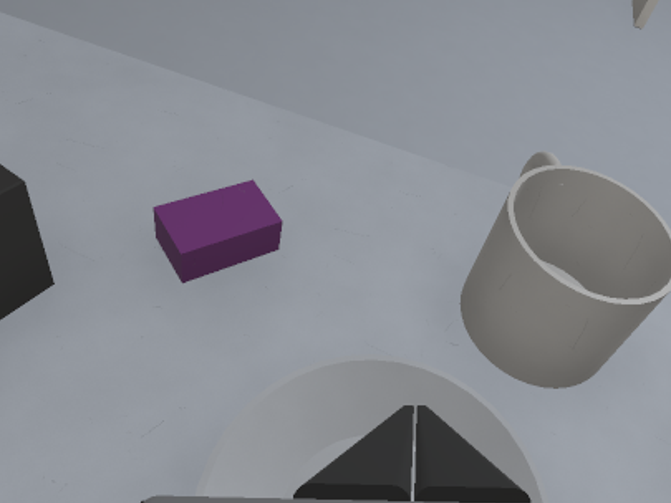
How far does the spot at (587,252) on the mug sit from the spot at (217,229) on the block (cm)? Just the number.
21
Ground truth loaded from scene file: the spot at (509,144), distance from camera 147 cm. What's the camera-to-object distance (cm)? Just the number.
147
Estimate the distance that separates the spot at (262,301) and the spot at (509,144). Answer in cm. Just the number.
126
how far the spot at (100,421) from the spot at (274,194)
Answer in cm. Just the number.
16
